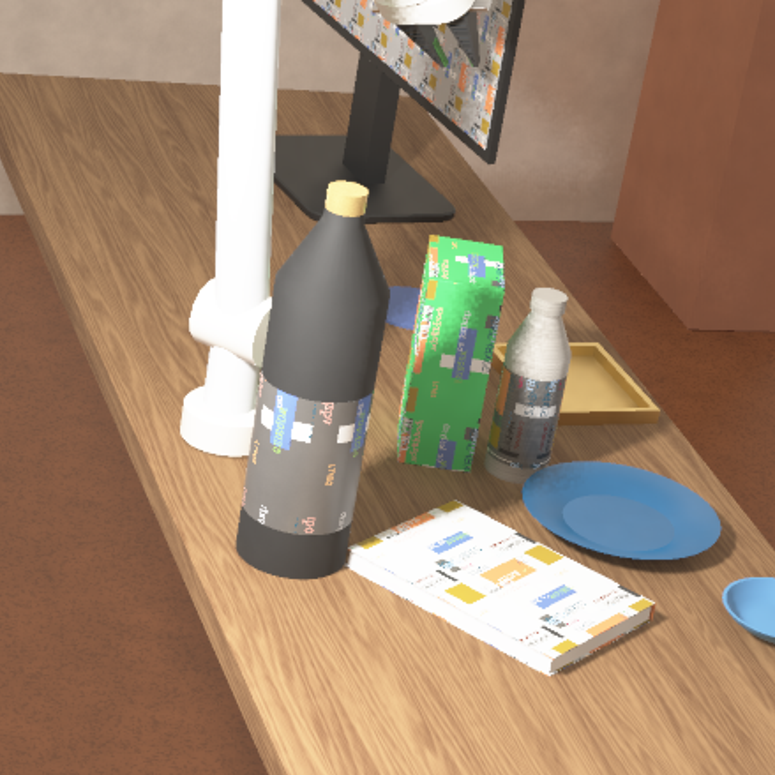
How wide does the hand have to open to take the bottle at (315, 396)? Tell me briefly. Probably around 0.08 m.
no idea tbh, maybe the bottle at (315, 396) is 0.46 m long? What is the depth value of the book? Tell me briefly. Approximately 2.16 m.
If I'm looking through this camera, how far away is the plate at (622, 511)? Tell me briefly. Roughly 2.34 m.
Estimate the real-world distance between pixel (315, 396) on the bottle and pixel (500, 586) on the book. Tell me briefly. Close to 0.22 m.
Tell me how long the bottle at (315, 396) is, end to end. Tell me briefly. 0.32 m end to end.
